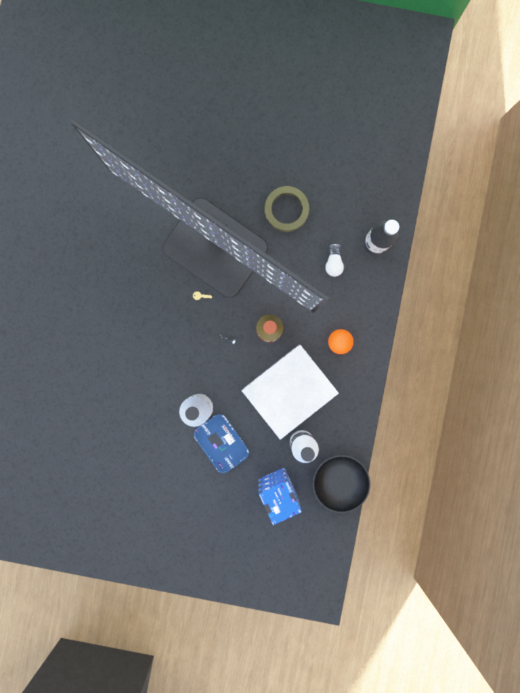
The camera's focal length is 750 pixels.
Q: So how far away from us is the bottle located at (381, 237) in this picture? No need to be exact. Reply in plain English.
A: The bottle located at (381, 237) sits about 1.7 meters away.
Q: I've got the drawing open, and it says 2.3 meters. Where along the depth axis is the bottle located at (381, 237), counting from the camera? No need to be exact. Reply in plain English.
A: Using the given value, 2.3 meters.
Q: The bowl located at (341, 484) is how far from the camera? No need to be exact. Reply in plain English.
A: The depth is 2.5 meters.
